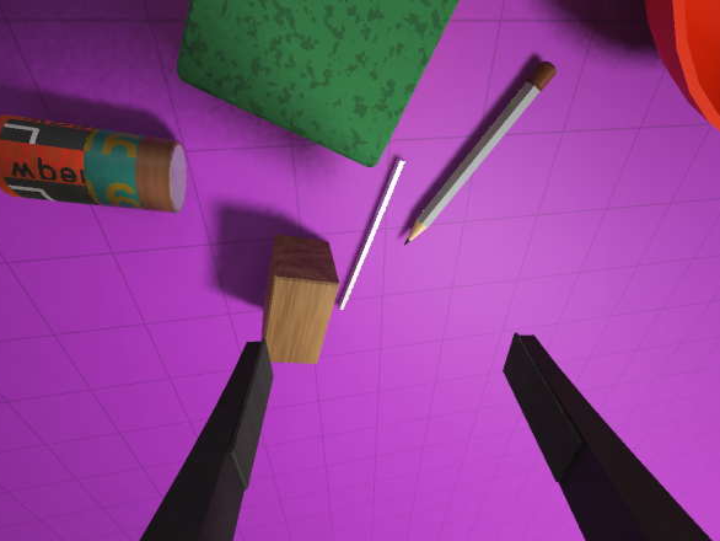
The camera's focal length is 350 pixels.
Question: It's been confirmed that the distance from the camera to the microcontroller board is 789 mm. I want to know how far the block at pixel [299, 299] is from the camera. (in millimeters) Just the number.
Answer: 136

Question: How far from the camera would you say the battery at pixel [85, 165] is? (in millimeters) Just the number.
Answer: 108

